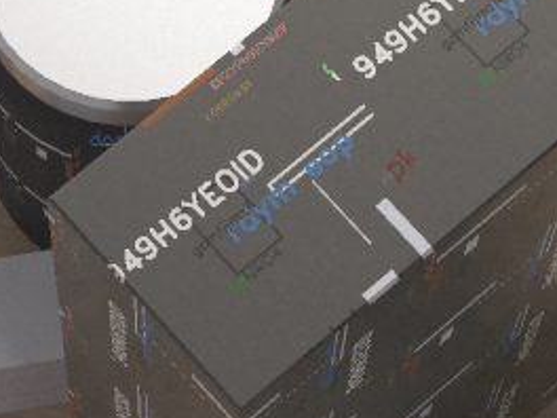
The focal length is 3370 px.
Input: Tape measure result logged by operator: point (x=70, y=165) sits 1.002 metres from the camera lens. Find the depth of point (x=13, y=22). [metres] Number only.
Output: 0.964
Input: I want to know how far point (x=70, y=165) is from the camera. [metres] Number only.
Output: 1.002
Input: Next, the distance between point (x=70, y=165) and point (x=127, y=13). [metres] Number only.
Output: 0.059
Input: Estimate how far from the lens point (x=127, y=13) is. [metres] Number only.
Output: 0.966
